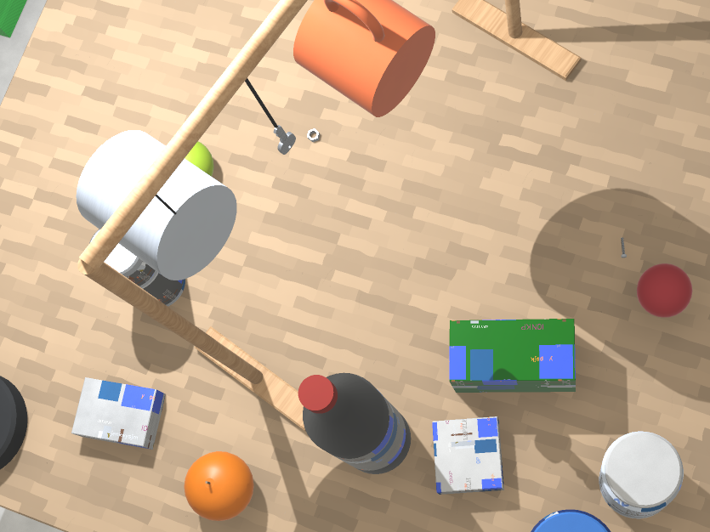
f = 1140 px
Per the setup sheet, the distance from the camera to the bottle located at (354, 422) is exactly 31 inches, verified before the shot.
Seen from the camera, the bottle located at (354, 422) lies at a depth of 31 inches.
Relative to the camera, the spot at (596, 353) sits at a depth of 37.1 inches.
